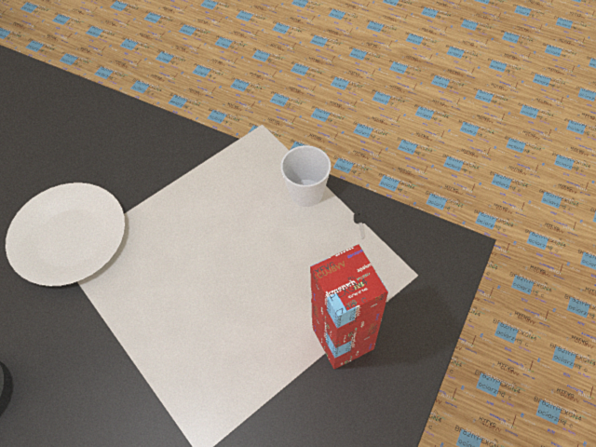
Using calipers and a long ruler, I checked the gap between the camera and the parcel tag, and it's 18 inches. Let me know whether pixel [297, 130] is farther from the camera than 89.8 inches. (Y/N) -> N.
